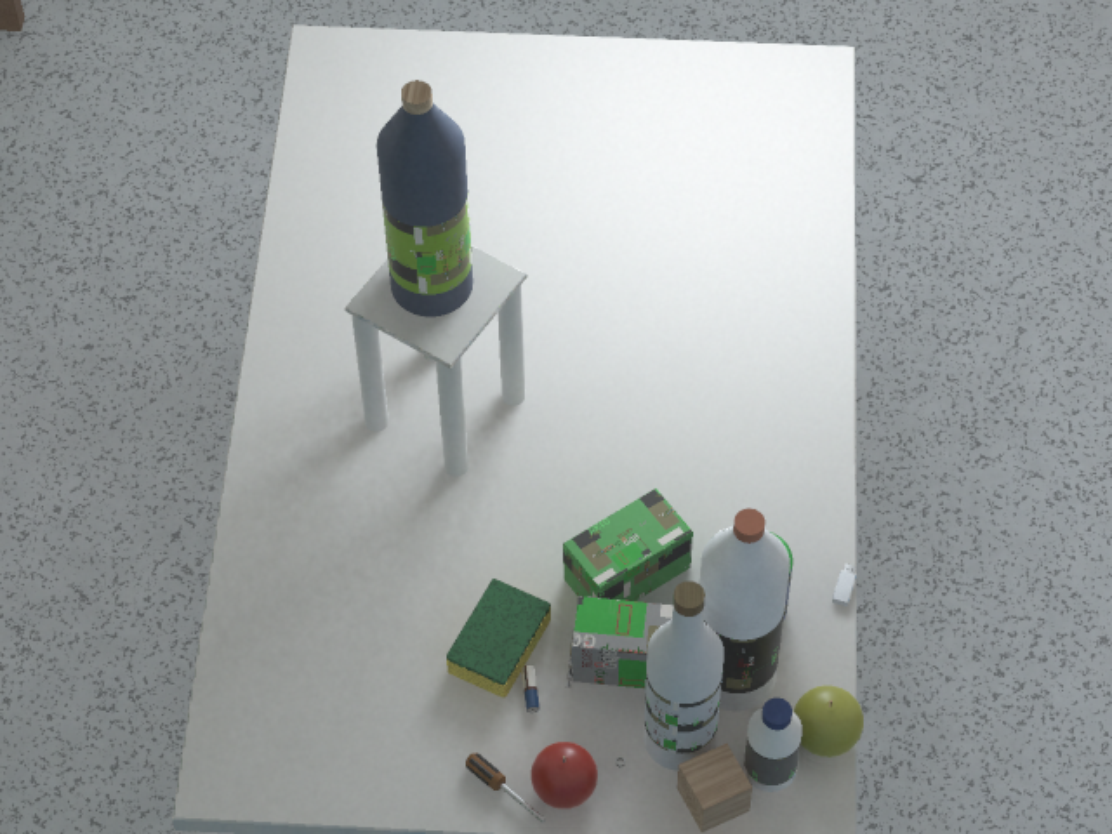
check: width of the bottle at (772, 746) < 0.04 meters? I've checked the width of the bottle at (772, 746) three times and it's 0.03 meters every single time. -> yes
